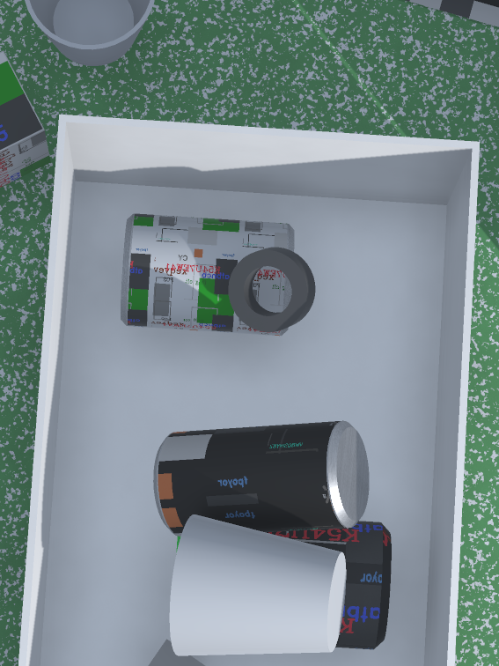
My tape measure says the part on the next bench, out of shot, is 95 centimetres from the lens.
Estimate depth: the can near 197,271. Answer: I'd say 184 centimetres.
